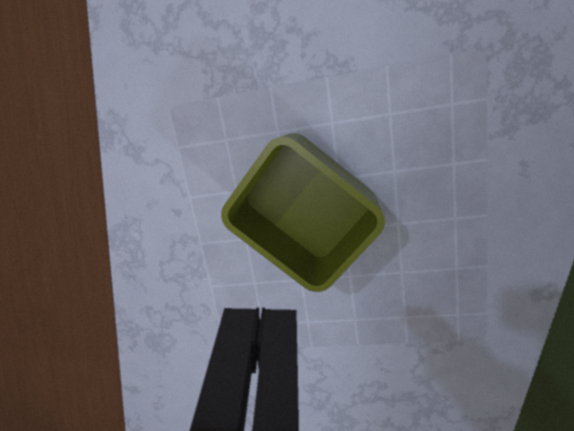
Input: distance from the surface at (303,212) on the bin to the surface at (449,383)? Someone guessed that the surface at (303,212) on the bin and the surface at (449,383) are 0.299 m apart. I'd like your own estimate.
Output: Straight line: 0.268 m.
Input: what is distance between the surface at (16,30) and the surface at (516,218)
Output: About 1.726 m.
